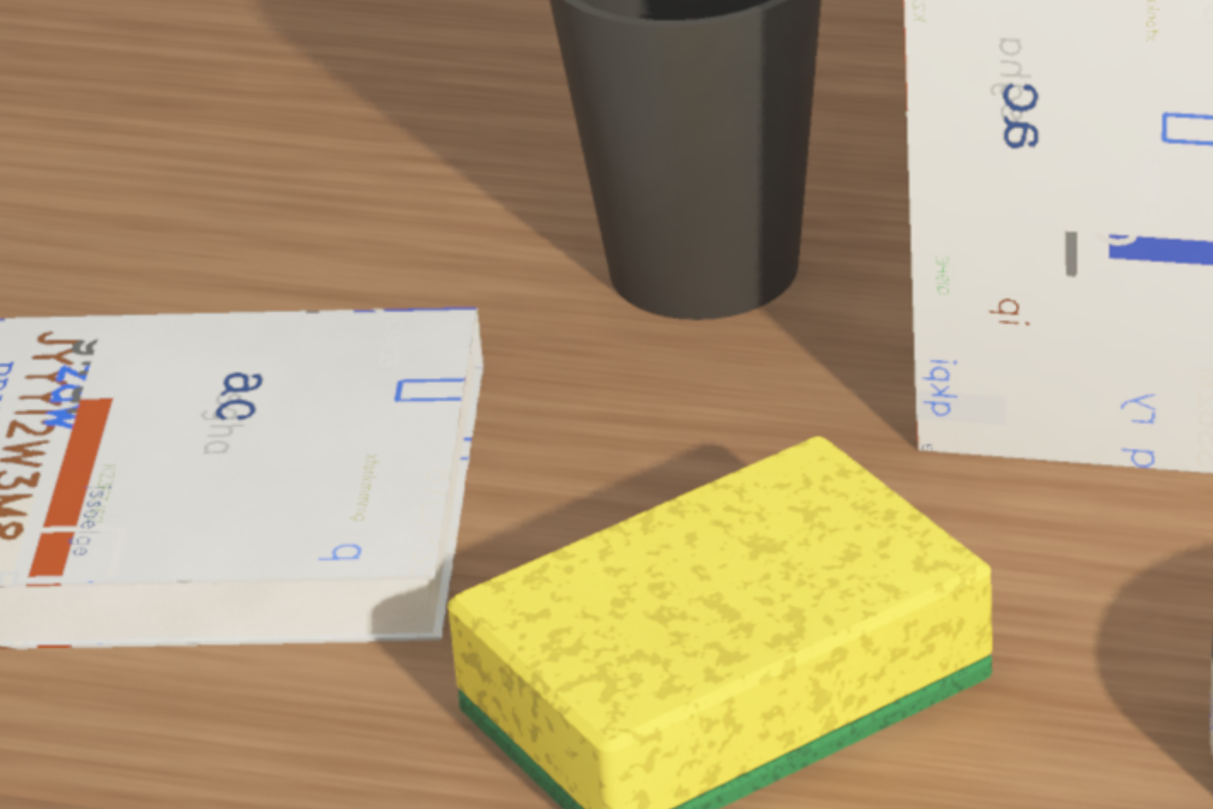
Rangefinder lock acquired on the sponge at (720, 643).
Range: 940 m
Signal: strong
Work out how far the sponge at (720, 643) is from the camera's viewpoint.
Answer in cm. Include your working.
940 m can't be right, so I'll go by the picture.
True size ≈ 11.4 cm
Edges: (498, 745), (942, 530)
Apparent size = √((942 - 498)² + (745 - 530)²) = 493 px
Focal length ≈ 4040 px
Depth = focal length × true size / apparent size = 4040 × 11.4 / 493 = 93.4 cm
